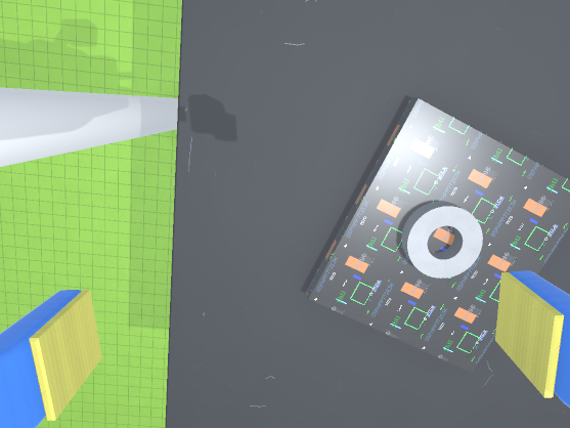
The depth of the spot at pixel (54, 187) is 129cm.
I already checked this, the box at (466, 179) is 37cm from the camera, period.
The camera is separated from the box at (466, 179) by 37cm.
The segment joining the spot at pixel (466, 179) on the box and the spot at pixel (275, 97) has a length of 19cm.
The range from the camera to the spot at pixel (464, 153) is 36cm.
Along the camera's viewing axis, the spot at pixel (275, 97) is 37cm out.
